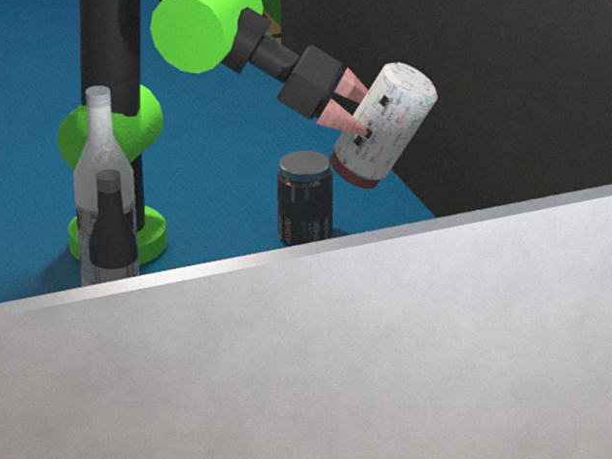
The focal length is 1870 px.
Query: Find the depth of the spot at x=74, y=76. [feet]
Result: 10.2 feet
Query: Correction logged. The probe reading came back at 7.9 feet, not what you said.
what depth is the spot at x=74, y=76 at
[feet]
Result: 7.9 feet
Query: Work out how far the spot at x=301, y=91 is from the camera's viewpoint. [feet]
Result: 5.8 feet
